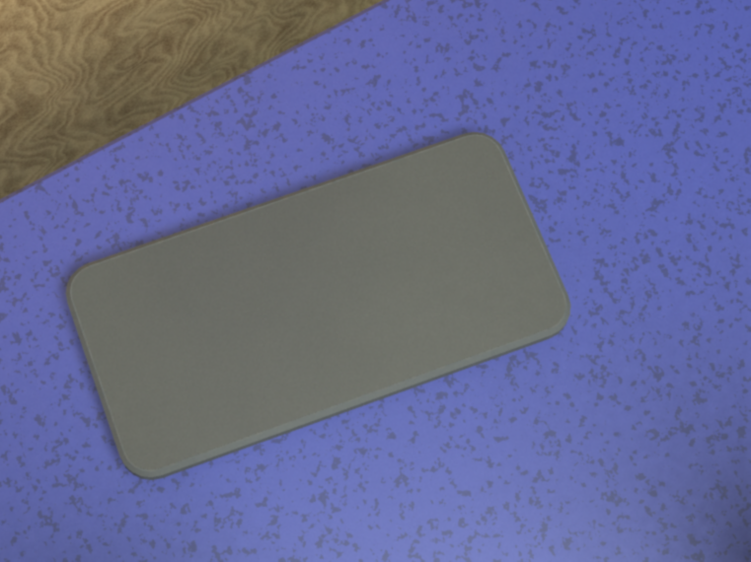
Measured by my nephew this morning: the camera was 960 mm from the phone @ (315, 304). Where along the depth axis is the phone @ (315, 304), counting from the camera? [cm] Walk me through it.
Distance from the camera = 96.0 cm, as given
There's nothing to calculate: the depth is 96.0 cm.
